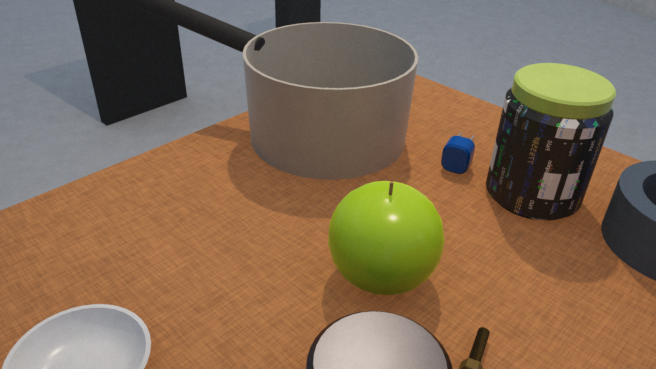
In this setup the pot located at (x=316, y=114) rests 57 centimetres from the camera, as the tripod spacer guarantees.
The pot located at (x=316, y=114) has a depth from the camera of 57 centimetres.
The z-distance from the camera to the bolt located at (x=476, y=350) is 41.9 centimetres.
